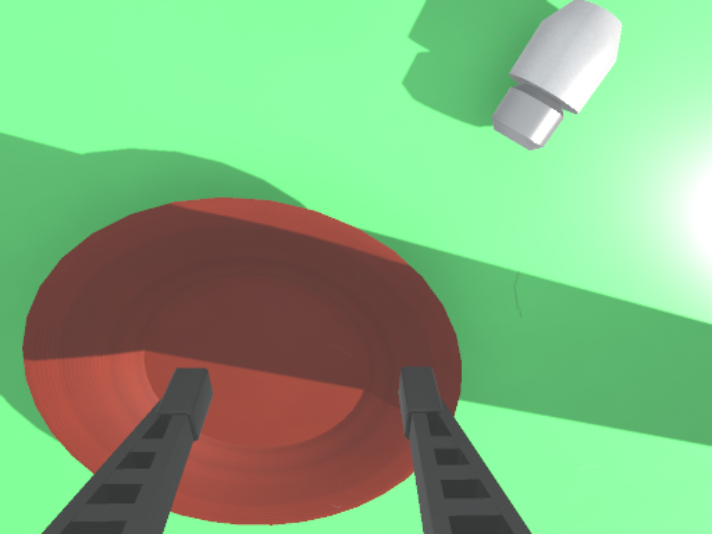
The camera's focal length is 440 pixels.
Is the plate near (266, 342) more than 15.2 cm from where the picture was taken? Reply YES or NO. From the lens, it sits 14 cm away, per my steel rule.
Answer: NO
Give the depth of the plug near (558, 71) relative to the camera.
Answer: 9.2 cm
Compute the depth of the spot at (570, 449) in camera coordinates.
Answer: 17.7 cm
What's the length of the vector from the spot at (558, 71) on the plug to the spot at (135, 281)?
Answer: 11.7 cm
